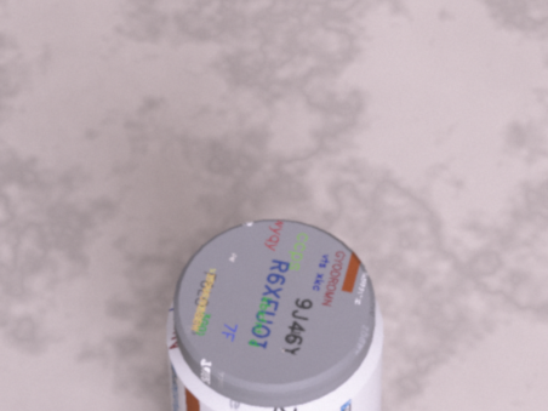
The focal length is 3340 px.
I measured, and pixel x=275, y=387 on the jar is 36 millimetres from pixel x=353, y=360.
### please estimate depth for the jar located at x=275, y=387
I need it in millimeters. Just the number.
1404

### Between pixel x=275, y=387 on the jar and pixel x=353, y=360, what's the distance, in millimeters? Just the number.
36

